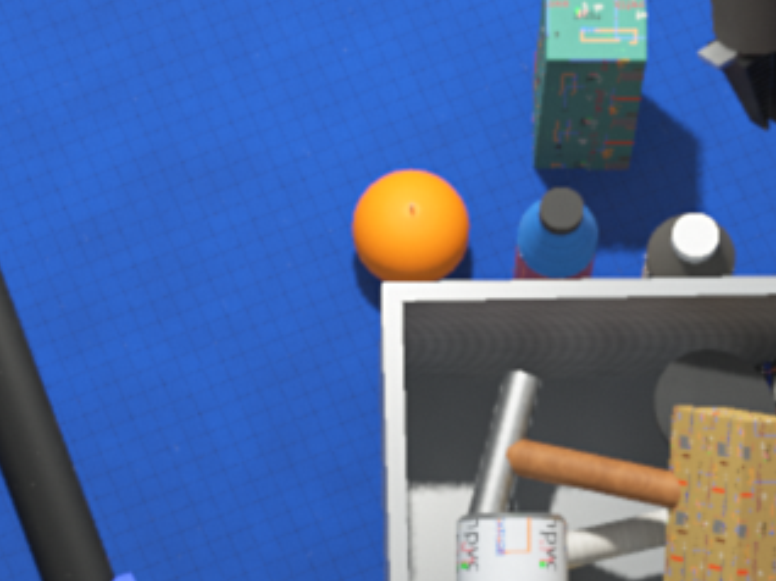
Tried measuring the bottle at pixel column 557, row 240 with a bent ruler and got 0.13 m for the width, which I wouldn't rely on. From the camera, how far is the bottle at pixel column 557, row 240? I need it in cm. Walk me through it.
True size ≈ 5.3 cm
Endpoints: (518, 234), (596, 234)
Size in pixels = 596 - 518 = 78 px
Focal length ≈ 5150 px
Distance = focal length * true size / size in pixels = 5150 * 5.3 / 78 = 349.9 cm
